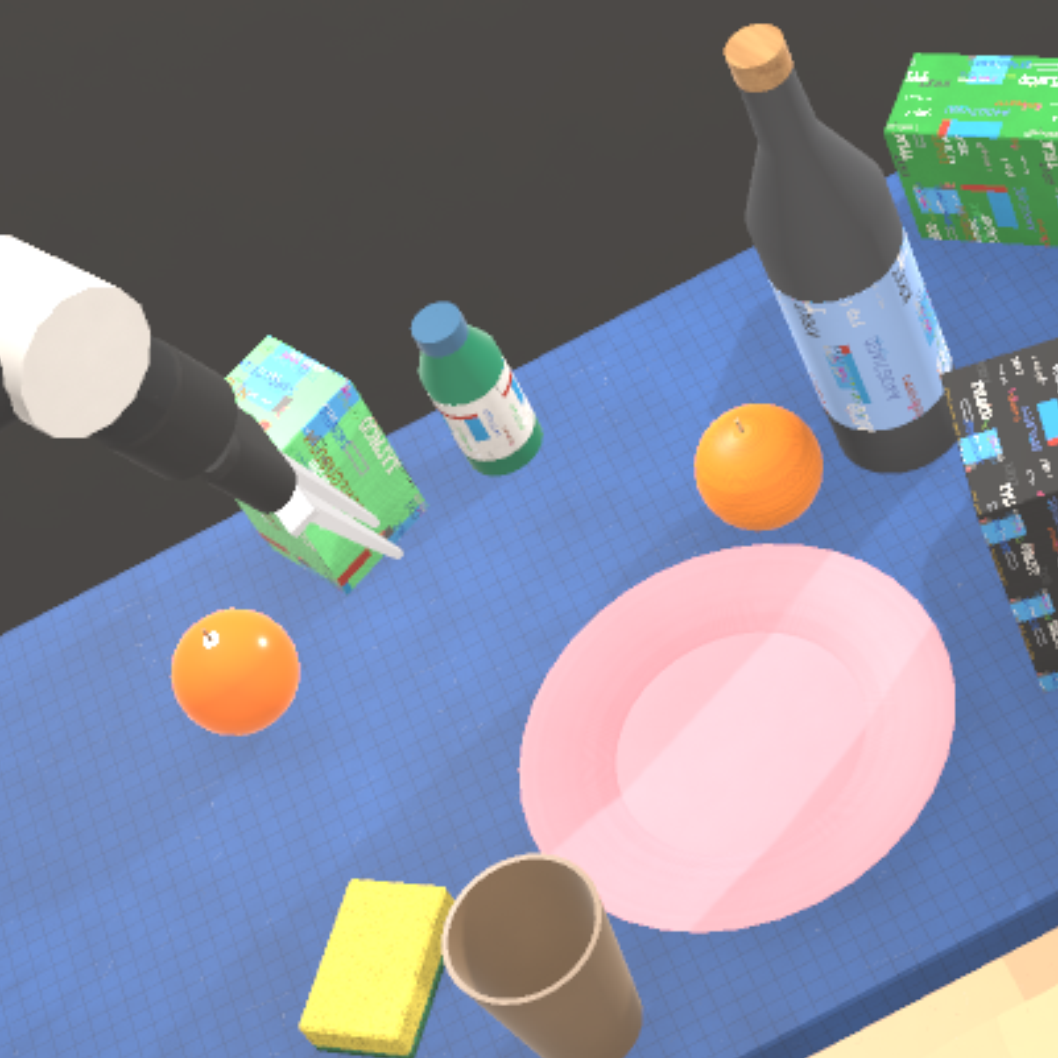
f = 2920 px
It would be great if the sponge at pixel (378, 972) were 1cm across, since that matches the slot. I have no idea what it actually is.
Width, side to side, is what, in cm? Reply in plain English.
Probably around 6cm.
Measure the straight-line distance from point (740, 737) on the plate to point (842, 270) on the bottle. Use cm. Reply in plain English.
25cm or so.
